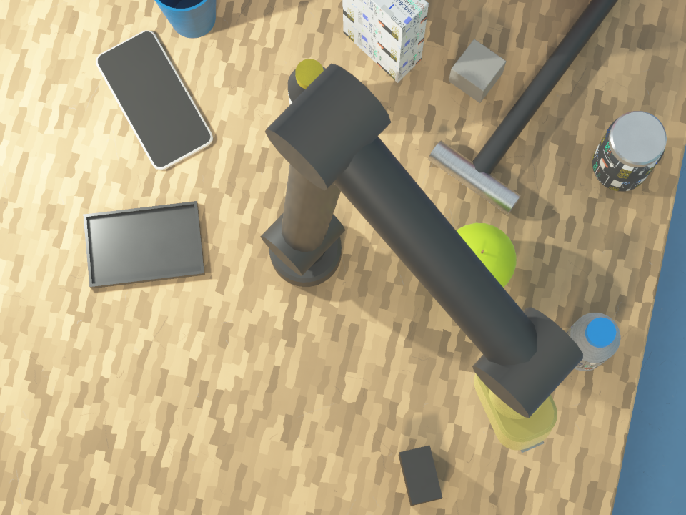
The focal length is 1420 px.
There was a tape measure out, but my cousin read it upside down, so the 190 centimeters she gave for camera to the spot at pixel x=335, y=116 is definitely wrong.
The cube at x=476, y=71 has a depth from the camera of 160 centimeters.
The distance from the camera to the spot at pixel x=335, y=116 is 98.8 centimeters.
